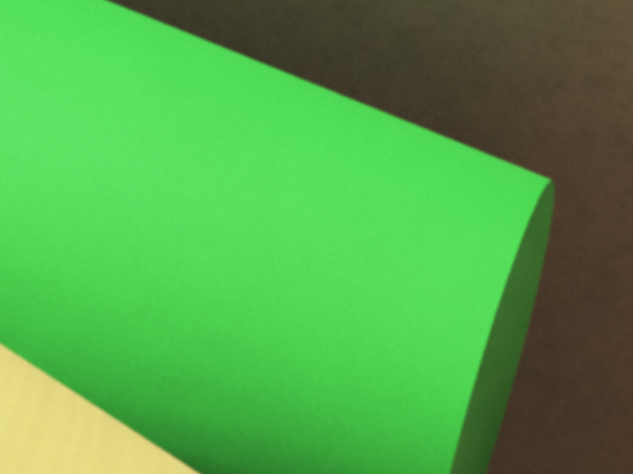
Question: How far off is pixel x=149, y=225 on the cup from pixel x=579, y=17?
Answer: about 83 millimeters

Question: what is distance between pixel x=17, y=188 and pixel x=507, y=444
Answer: about 147 millimeters

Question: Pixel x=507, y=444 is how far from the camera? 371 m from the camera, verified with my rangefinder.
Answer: It looks closer to 371 millimeters, so I'd double-check that 371 m.

